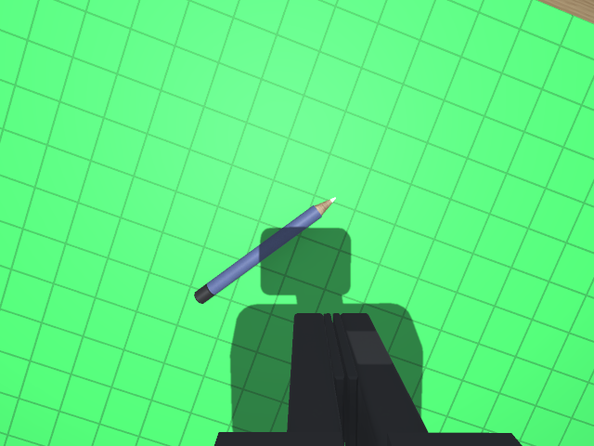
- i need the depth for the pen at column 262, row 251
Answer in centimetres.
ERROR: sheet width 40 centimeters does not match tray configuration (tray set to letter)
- approx. 23.4 centimeters
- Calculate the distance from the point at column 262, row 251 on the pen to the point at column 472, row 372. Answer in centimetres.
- approx. 18.5 centimeters
